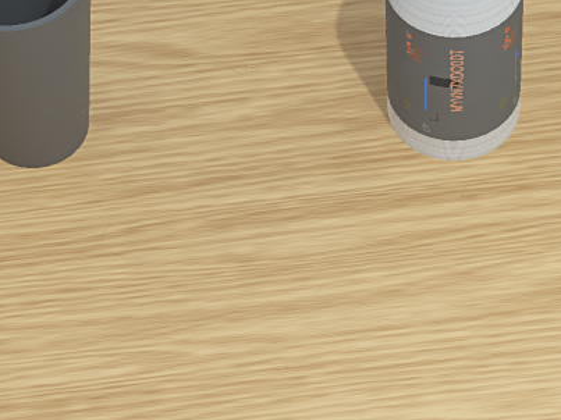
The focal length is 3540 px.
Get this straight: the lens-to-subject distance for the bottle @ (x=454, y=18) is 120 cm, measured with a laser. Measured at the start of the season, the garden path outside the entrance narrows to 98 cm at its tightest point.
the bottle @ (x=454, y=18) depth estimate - 120 cm.
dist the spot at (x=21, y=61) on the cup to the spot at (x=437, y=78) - 14 cm.
